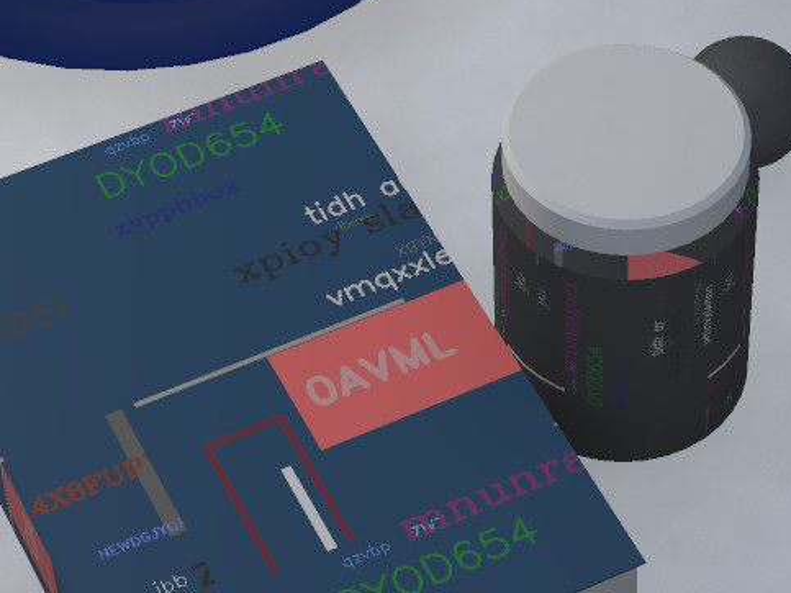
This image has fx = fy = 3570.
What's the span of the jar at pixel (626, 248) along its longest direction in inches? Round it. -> 5 inches.
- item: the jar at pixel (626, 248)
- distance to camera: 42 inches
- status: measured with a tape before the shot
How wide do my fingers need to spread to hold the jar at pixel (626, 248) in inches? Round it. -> 3 inches.
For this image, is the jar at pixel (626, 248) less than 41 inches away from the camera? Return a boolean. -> False
